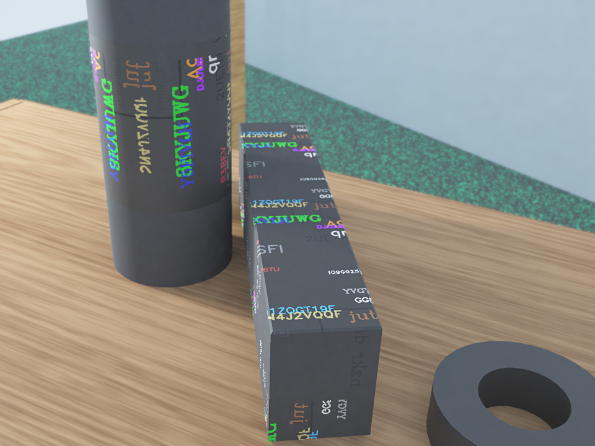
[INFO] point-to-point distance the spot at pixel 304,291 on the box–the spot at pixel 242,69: 125 inches.
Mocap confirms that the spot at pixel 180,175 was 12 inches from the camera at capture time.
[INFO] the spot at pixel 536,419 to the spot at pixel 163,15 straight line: 8 inches.
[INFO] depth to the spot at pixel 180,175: 12 inches.
